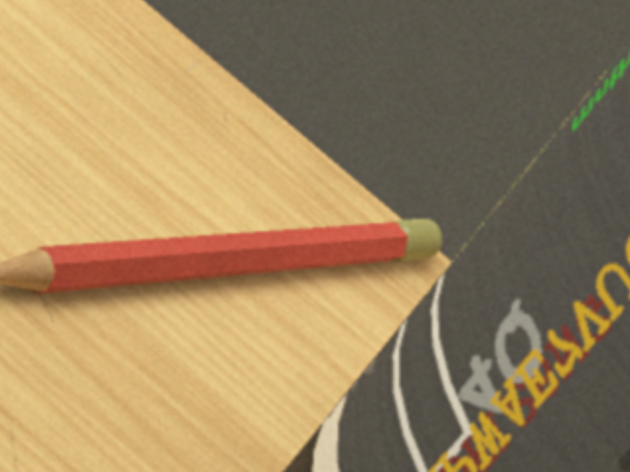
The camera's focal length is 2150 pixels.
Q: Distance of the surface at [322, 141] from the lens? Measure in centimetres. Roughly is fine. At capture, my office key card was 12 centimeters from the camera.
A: Around 246 centimeters
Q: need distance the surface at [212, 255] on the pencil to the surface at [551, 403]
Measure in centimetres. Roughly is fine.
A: Around 13 centimeters
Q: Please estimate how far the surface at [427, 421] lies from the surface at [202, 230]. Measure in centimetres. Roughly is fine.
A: Around 13 centimeters
